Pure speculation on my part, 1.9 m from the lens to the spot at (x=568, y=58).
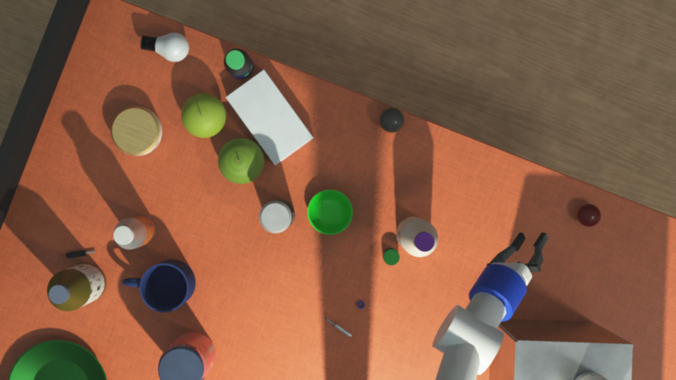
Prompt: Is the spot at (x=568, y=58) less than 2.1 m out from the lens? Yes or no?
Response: no

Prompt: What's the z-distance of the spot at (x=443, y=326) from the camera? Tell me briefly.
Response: Estimated at 1.44 m.

